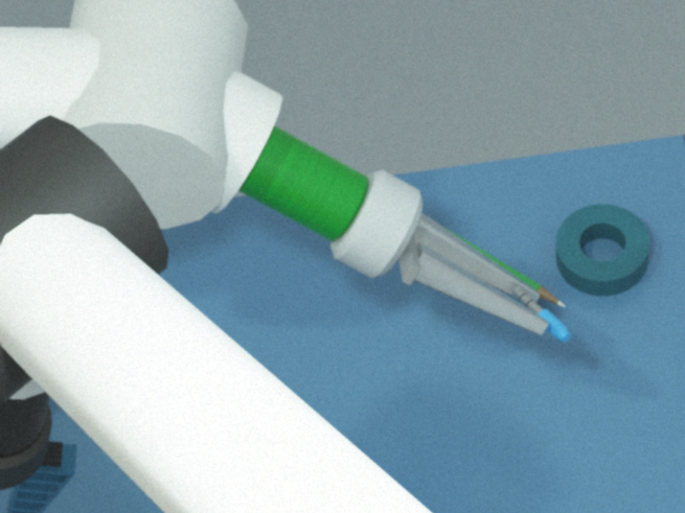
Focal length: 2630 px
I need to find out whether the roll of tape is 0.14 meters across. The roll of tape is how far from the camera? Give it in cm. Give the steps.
Physical size ≈ 6.3 cm
Edges: (556, 250), (648, 250)
Apparent size = 648 - 556 = 92 px
Distance = focal length × physical size / apparent size = 2630 × 6.3 / 92 = 180.1 cm
